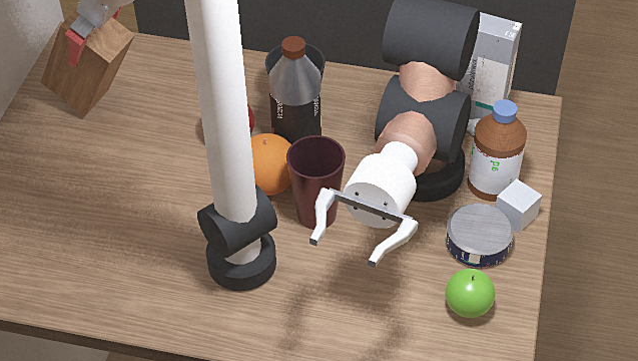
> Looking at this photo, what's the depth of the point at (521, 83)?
Around 1.907 m.
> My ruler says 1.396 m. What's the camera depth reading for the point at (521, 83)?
The stated value is 1.396 m.
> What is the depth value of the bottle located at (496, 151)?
The depth is 0.953 m.
